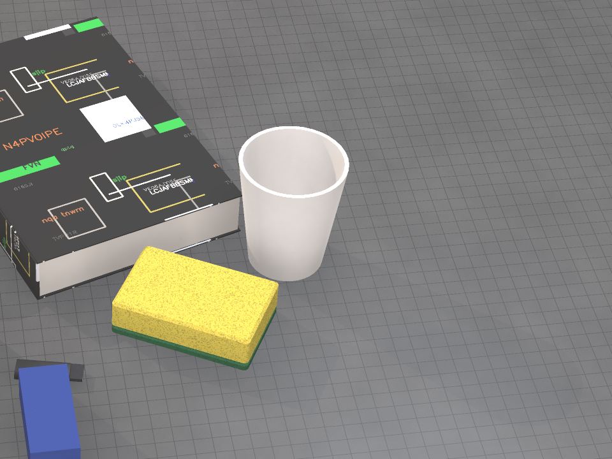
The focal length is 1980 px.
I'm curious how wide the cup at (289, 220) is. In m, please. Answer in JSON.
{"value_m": 0.07}
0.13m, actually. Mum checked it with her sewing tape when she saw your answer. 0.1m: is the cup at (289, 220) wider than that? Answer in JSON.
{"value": true}
